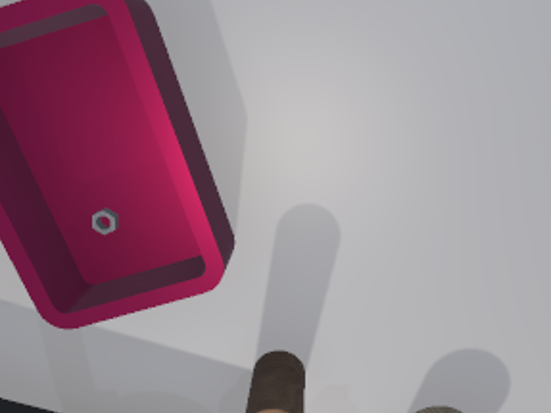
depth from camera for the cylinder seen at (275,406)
226mm or so.
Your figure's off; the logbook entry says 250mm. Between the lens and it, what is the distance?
Depth: 250mm.
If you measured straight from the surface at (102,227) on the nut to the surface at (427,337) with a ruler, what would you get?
It comes to 177mm.
